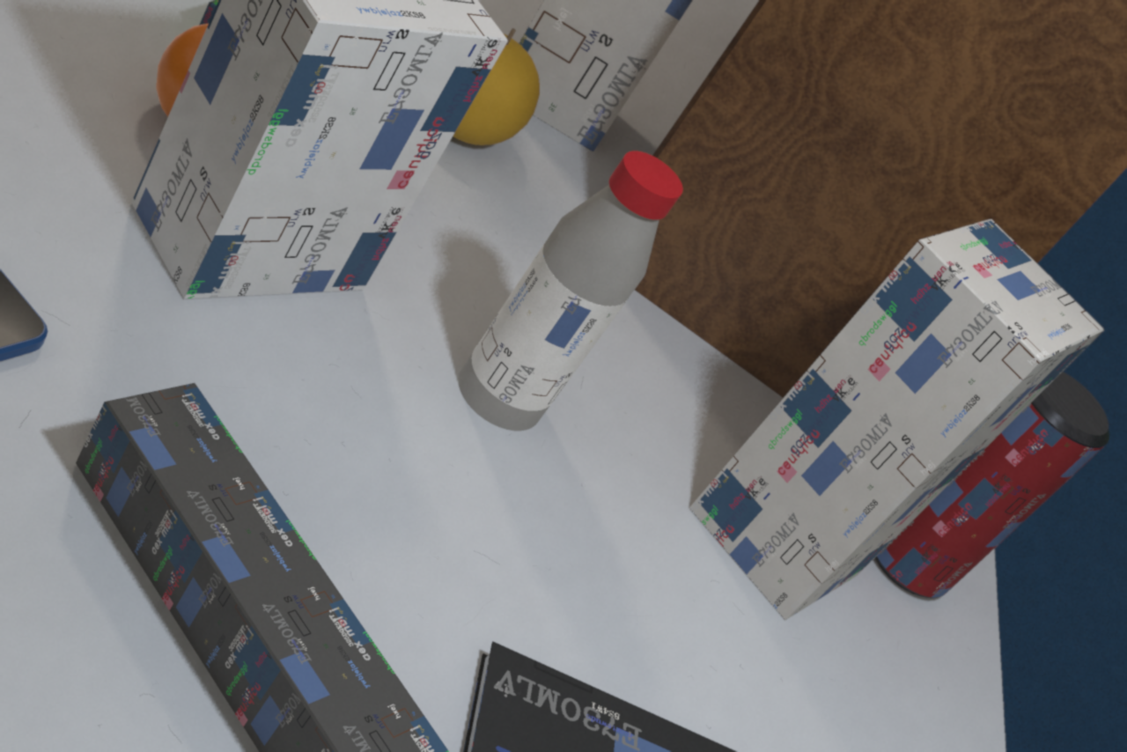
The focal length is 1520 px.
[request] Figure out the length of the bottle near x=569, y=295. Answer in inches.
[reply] 6 inches
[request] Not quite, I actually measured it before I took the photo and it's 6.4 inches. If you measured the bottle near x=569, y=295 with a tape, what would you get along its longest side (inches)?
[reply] 6.4 inches
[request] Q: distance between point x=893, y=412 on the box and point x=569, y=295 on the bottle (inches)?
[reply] 6.5 inches
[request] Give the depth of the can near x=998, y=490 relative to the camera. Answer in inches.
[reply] 31.7 inches
